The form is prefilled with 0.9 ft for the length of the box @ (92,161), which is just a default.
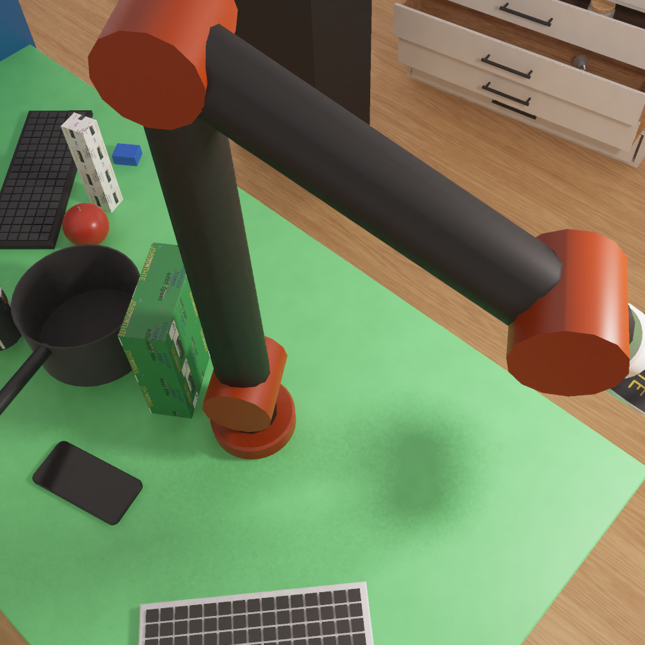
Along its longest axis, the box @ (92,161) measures 0.6 ft.
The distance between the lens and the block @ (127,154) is 5.1 ft.
